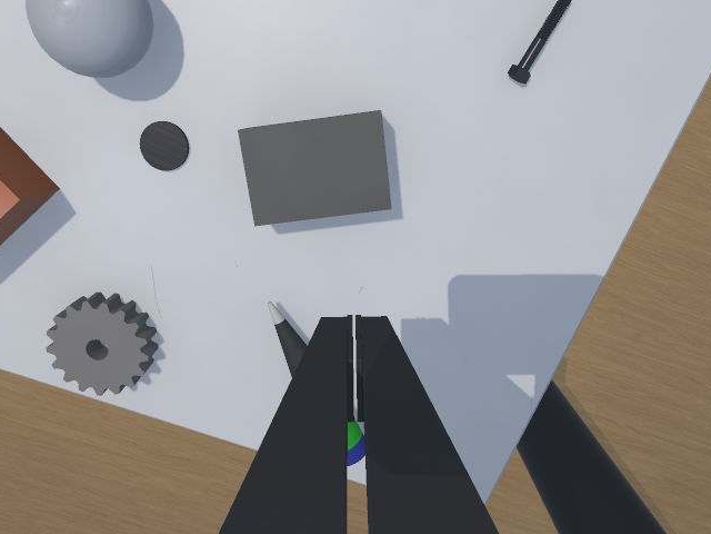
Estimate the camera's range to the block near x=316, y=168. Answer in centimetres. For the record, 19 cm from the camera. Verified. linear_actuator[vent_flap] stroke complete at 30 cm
The camera sees the block near x=316, y=168 at a depth of 19 cm.
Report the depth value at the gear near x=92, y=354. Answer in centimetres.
Measured from the camera, the gear near x=92, y=354 is 22.2 cm away.
